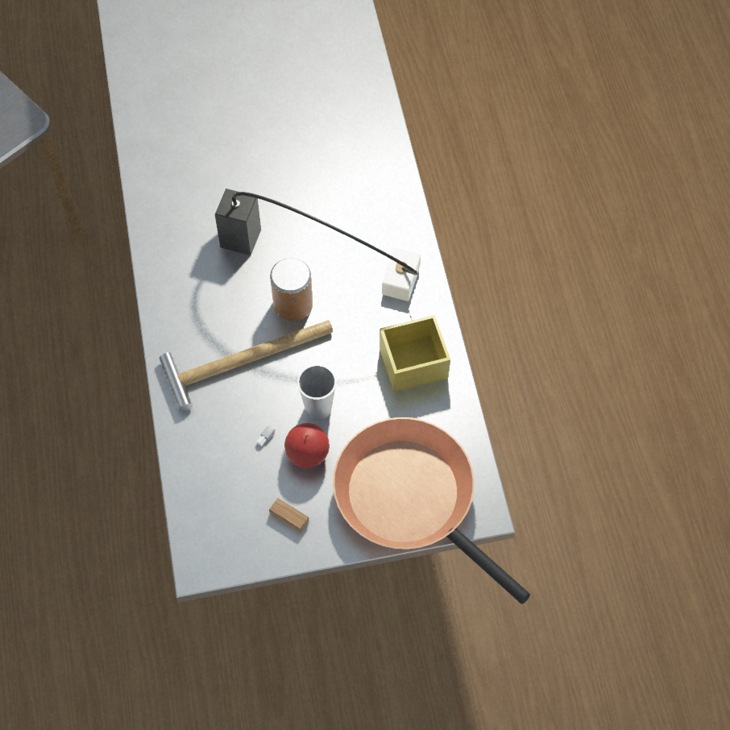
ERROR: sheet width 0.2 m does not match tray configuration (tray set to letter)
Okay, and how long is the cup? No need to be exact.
0.1 m
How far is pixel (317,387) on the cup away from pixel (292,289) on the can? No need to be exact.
0.2 m
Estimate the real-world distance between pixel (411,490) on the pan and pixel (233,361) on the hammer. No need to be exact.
0.4 m
